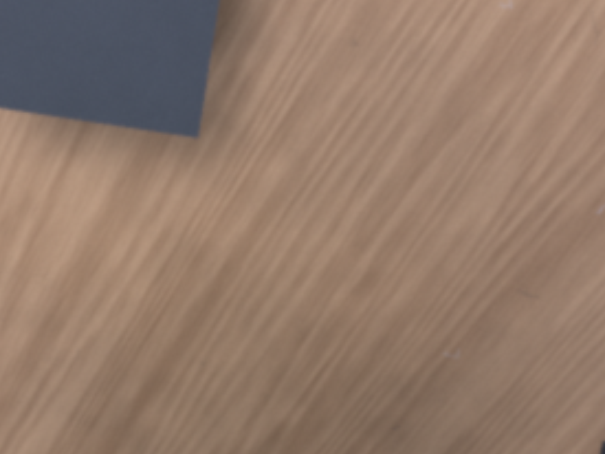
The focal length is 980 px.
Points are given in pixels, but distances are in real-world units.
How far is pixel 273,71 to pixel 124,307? Estimated: 7 centimetres.
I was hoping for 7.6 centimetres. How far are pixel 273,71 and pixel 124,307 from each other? roughly 7 centimetres
